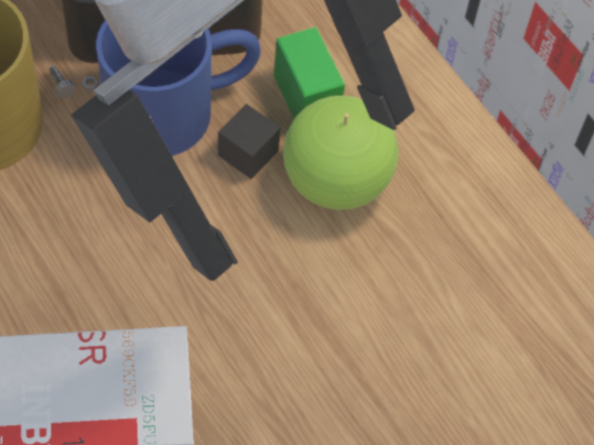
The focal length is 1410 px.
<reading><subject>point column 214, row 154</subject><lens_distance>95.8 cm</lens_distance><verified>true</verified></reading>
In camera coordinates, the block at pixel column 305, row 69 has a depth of 94 cm.
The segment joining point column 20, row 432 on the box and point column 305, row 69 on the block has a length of 37.8 cm.
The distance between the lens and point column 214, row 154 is 95.8 cm.
